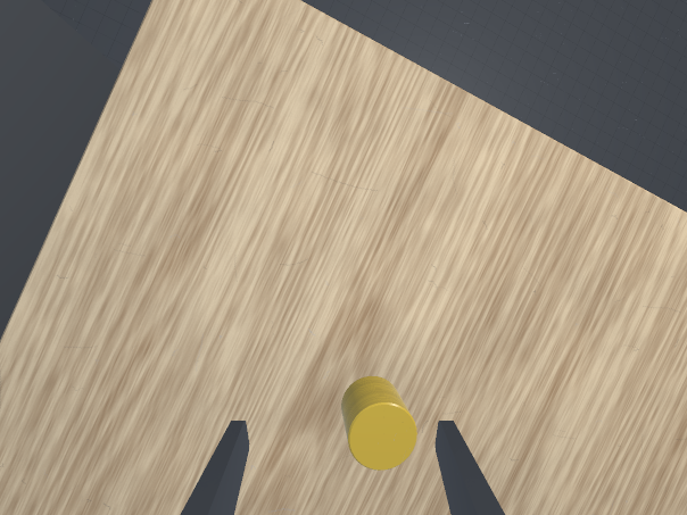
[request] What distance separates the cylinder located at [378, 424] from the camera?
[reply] 17 centimeters
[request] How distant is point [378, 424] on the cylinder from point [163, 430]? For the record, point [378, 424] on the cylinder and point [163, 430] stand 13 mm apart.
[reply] 13 mm can't be right. It looks like about 13 centimeters.
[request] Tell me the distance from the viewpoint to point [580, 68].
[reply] 110 centimeters
